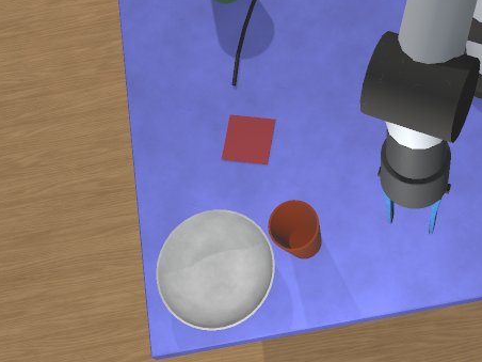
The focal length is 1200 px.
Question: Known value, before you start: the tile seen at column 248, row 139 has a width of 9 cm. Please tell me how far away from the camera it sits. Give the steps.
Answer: Physical size ≈ 9.0 cm (your figure)
Endpoints: (226, 136), (270, 141)
Apparent size = √((270 - 226)² + (141 - 136)²) = 44 px
Distance = focal length · physical size / apparent size = 1200 · 9.0 / 44 = 245.5 cm
